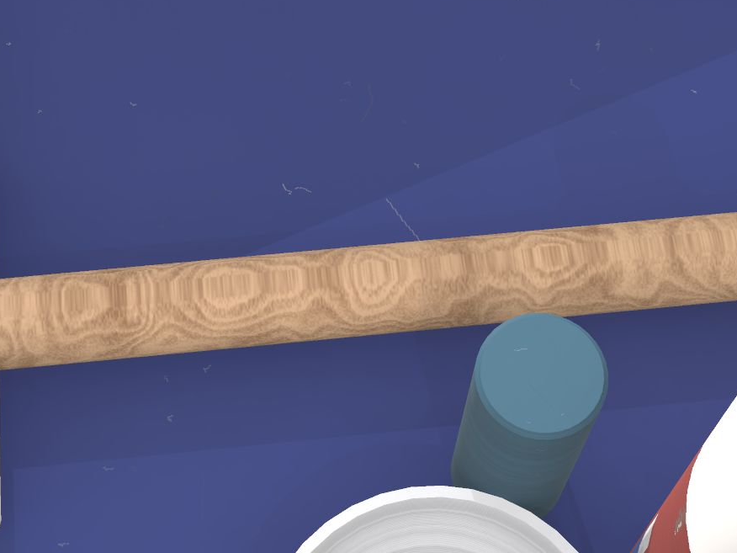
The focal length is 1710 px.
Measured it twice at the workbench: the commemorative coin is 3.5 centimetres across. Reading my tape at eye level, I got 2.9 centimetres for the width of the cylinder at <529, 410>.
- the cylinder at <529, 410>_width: 2.9 centimetres
